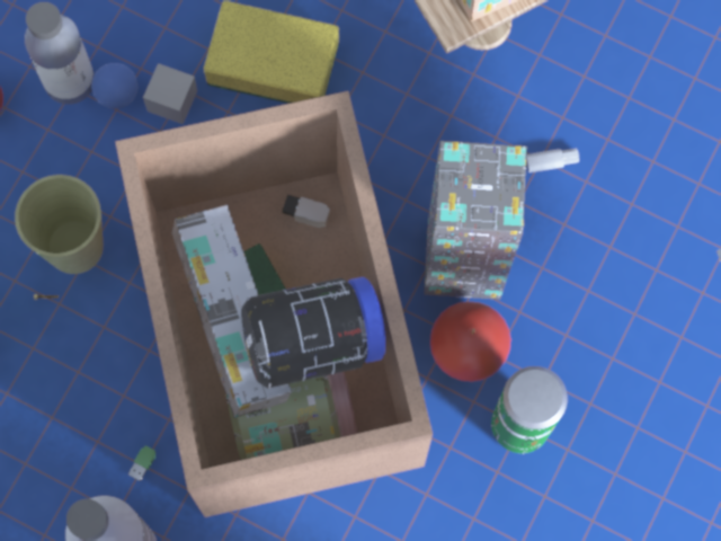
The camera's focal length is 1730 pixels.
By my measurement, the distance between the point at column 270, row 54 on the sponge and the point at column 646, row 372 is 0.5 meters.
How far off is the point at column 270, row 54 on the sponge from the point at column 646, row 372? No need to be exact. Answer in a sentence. Measured point to point, the point at column 270, row 54 on the sponge and the point at column 646, row 372 are 0.5 meters apart.
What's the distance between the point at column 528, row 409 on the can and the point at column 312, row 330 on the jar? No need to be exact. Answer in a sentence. Measured point to point, the point at column 528, row 409 on the can and the point at column 312, row 330 on the jar are 0.2 meters apart.
